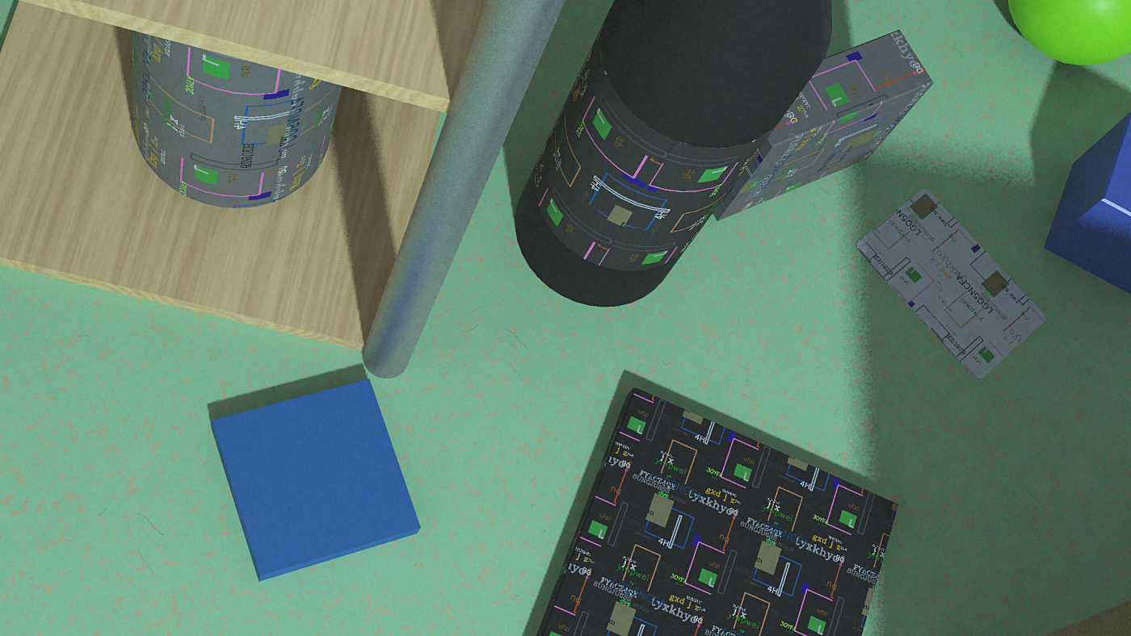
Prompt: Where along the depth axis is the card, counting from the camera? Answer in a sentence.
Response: It's 778 mm away.

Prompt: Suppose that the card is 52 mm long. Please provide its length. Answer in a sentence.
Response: I'll go with the given 52 mm.

